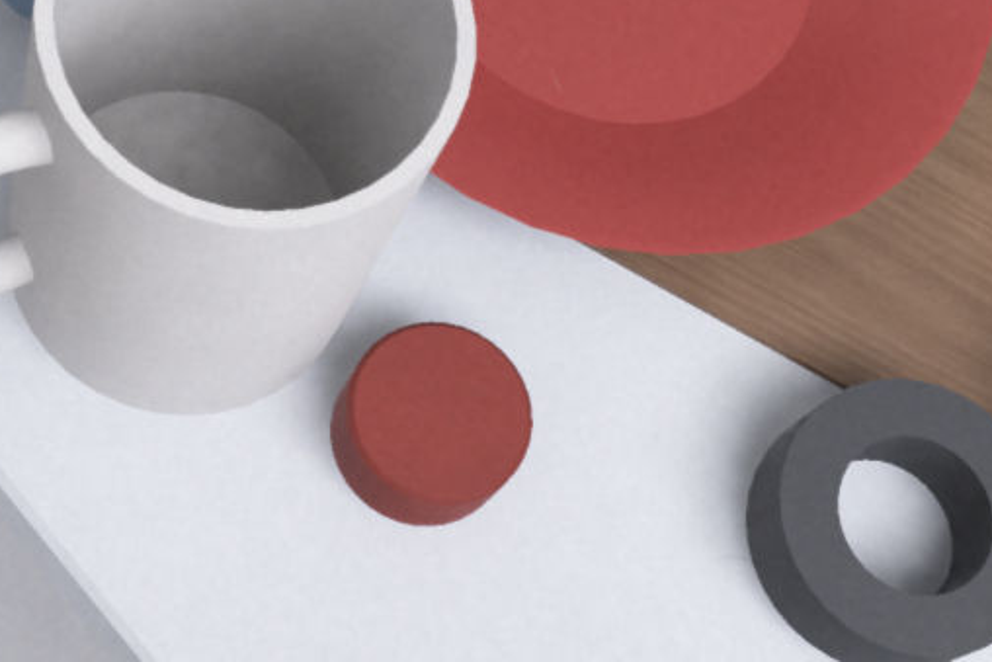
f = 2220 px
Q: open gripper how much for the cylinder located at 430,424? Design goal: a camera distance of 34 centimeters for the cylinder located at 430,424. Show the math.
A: Distance ≈ 43.6 cm
Edges: (357, 496), (500, 352)
Span in the image = sqrt((500 - 357)^2 + (496 - 352)^2) = 203 px
True span = distance * span in the image / focal length = 43.6 * 203 / 2220 = 4.0 cm
